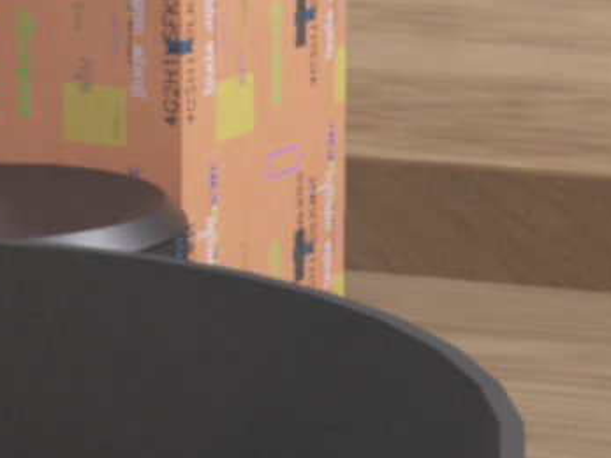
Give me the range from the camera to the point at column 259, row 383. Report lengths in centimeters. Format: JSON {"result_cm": 37.7}
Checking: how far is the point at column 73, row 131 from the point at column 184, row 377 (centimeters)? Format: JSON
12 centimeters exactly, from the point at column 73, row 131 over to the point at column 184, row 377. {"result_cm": 12}
